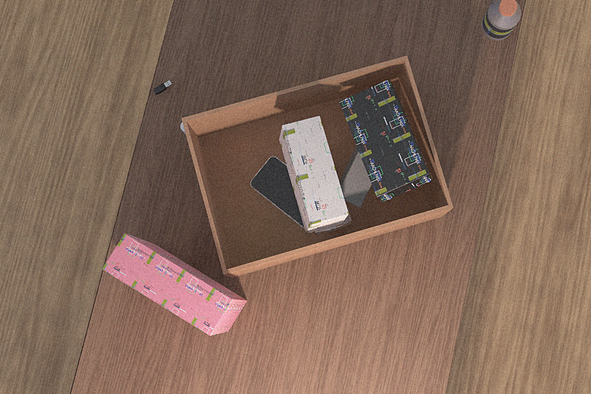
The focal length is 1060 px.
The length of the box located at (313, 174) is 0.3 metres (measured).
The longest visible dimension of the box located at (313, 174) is 0.3 metres.
